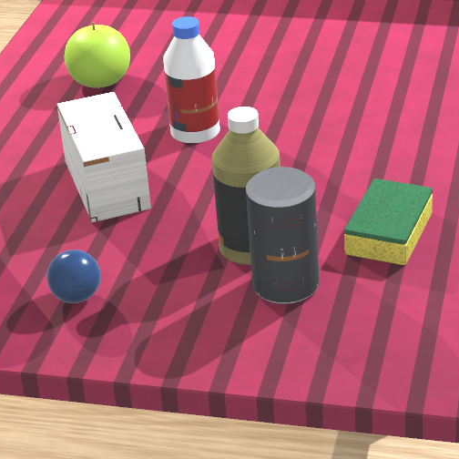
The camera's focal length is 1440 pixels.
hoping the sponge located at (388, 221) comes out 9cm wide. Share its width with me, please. approximately 7cm
